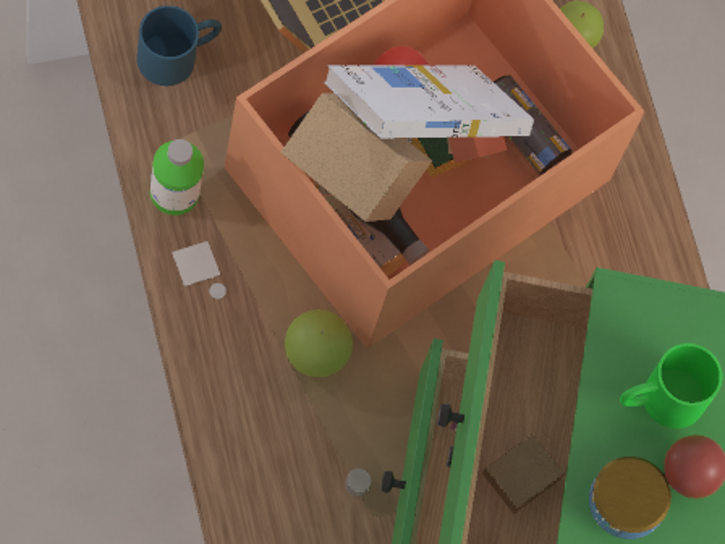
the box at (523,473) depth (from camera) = 10.6 feet
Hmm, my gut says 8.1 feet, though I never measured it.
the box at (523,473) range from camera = 10.6 feet
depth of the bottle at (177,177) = 11.6 feet
